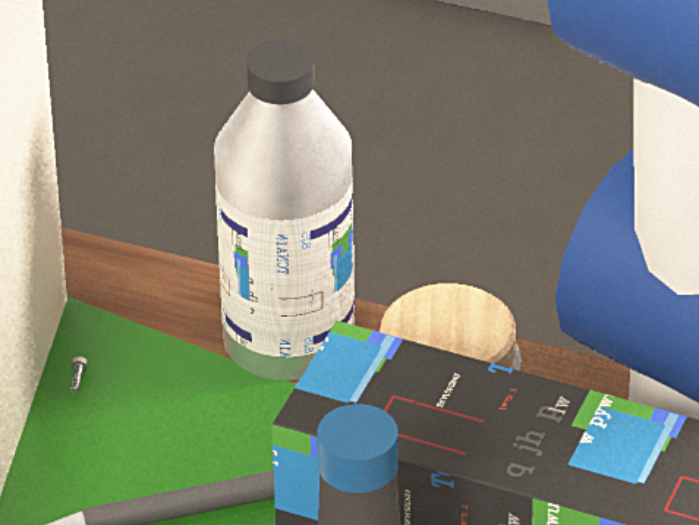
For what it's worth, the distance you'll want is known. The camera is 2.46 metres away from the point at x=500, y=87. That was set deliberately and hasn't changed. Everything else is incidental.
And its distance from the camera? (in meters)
2.46 metres.

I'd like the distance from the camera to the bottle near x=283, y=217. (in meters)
~1.22 metres.

